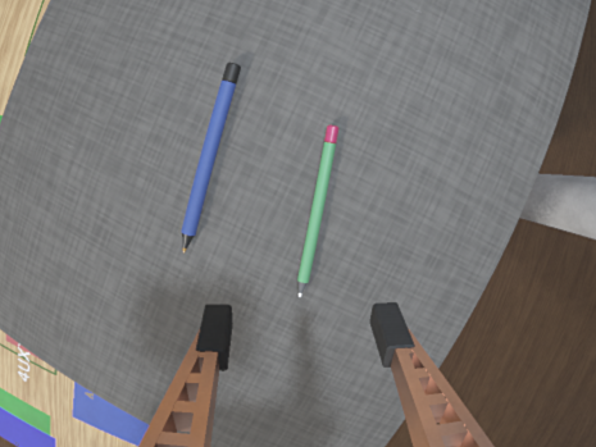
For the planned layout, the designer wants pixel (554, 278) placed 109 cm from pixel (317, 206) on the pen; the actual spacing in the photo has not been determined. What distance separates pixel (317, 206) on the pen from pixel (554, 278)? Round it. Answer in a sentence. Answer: My estimate is 119 cm.
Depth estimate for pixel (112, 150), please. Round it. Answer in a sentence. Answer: The depth is 28 cm.
